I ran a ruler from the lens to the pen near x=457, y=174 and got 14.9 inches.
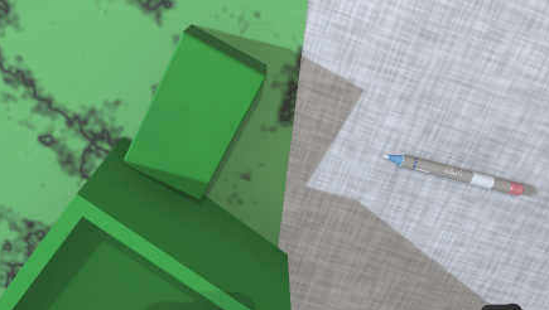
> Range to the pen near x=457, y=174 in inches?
14.9 inches
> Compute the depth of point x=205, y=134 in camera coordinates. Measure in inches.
13.1 inches
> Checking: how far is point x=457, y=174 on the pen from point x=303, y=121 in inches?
4.4 inches
